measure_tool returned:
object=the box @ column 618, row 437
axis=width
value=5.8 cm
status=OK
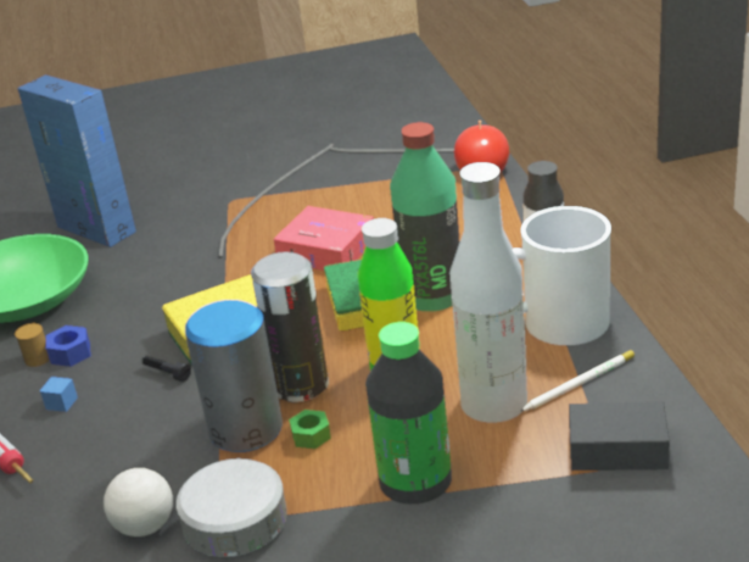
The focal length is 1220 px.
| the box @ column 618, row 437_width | 5.8 cm |
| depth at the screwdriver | 78.2 cm |
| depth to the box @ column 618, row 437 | 73.4 cm |
